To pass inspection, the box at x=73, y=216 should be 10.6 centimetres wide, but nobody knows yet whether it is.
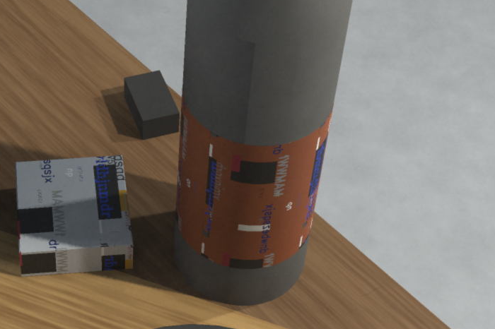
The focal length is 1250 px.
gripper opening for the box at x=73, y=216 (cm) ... 7.4
